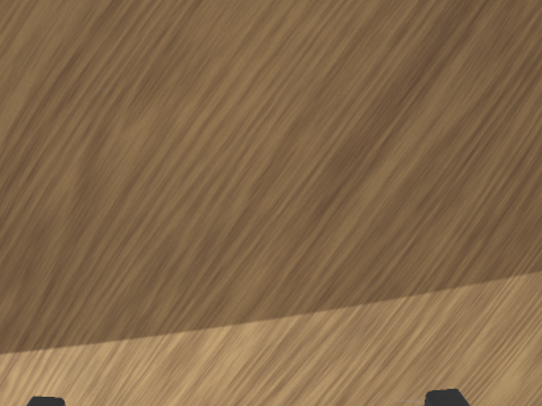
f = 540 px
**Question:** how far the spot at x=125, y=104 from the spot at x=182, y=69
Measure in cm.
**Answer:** Straight line: 2.2 cm.

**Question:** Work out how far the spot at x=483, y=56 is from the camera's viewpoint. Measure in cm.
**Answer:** 17.8 cm from the camera.

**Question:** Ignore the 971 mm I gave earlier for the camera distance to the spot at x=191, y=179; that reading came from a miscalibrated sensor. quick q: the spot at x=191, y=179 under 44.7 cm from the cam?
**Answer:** Yes

